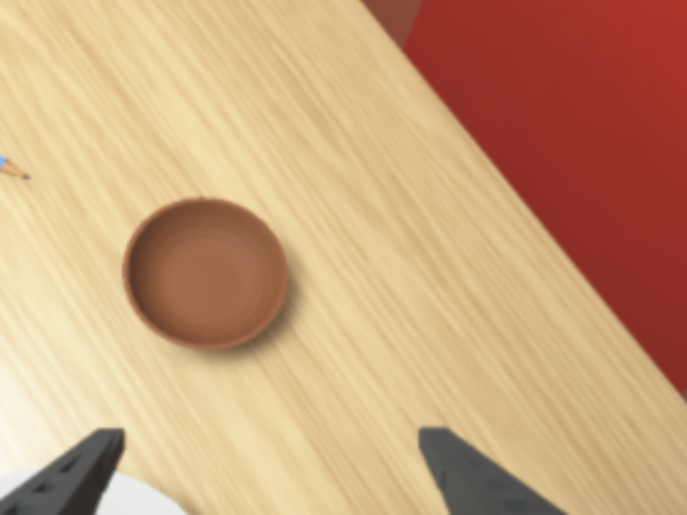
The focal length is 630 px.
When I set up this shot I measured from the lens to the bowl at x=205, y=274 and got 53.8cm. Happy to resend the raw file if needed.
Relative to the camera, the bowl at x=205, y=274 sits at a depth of 53.8cm.
